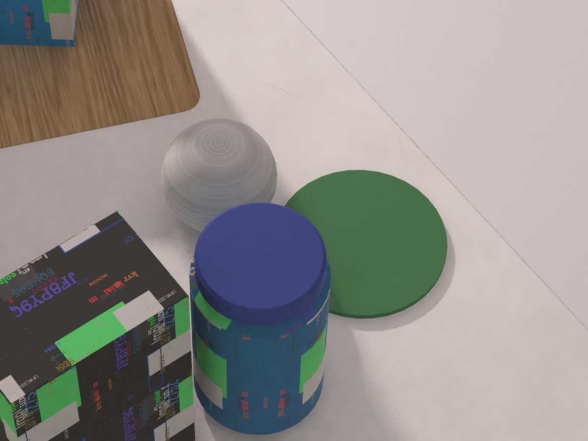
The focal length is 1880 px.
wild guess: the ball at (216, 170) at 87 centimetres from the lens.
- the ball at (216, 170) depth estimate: 104 centimetres.
